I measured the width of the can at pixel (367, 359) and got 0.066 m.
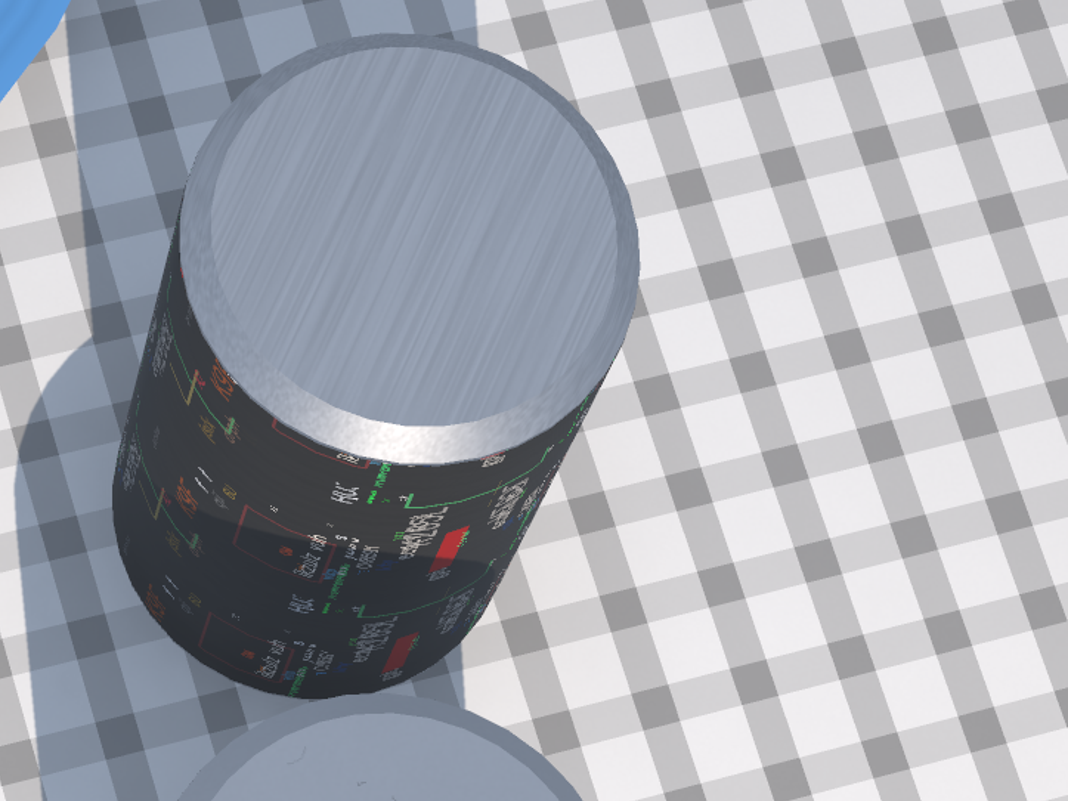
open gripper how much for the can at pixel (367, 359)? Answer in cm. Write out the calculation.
Actual size ≈ 6.6 cm (your figure)
There's nothing to calculate: the width is 6.6 cm.
